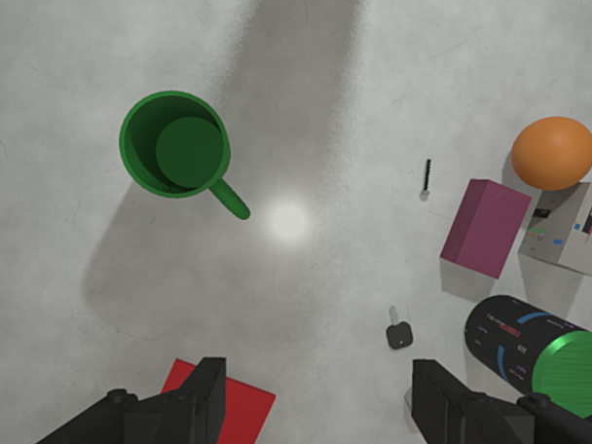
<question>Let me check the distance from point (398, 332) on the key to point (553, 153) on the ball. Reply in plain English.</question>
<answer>About 8.4 in, straight-line.</answer>
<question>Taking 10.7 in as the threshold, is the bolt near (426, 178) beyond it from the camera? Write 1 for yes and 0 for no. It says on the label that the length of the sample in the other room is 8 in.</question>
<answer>1</answer>
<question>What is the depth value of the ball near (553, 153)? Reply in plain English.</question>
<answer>Its depth is about 14.2 in.</answer>
